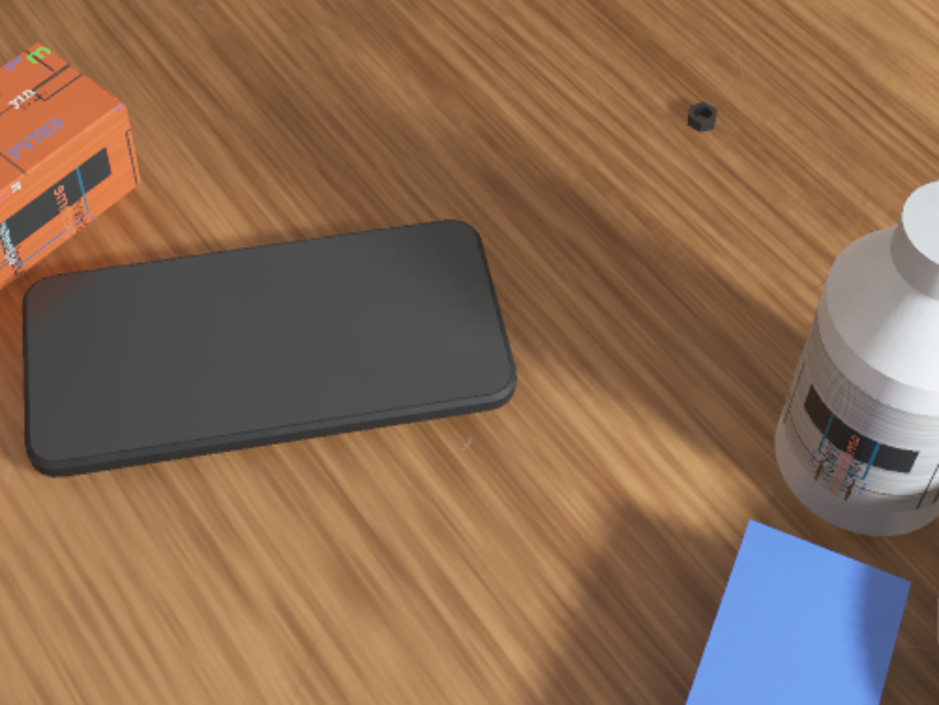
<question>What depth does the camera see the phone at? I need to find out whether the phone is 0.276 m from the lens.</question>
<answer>Seen from the camera, the phone lies at a depth of 0.487 m.</answer>
